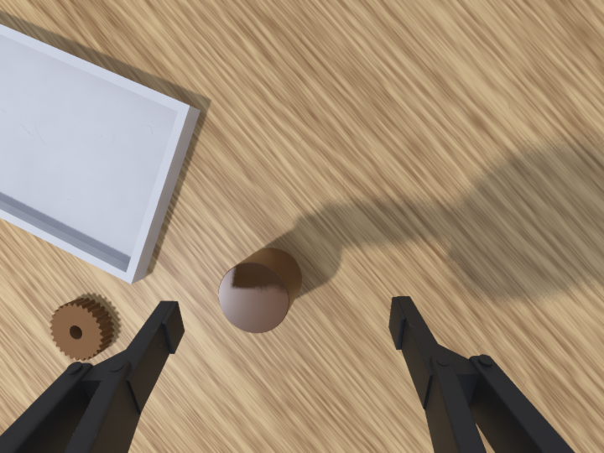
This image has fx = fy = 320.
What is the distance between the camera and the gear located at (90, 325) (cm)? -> roughly 24.2 centimetres
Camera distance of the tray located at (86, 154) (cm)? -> roughly 23.3 centimetres
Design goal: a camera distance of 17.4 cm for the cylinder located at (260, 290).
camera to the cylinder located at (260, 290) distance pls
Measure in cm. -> roughly 18.2 centimetres
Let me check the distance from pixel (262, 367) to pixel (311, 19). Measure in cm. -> roughly 23.3 centimetres
